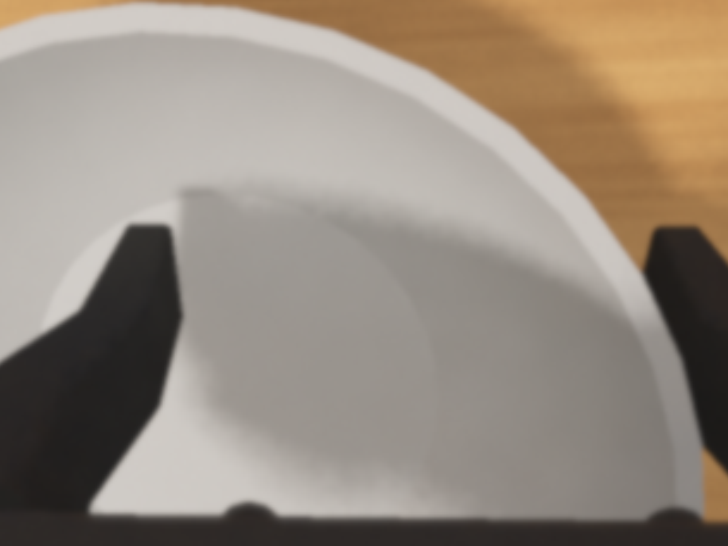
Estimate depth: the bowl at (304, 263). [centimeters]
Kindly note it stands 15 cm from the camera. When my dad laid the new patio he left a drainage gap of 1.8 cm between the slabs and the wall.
It's 15 cm away.
